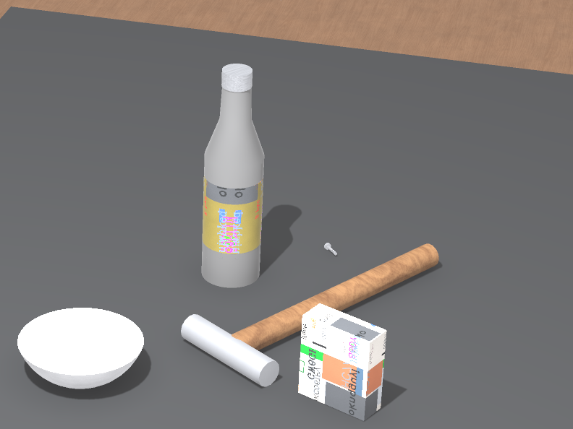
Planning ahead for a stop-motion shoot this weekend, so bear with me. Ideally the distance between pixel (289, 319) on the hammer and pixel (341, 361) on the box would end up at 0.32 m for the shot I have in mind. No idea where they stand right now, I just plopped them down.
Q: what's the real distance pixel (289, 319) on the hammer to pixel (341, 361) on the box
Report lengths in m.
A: 0.13
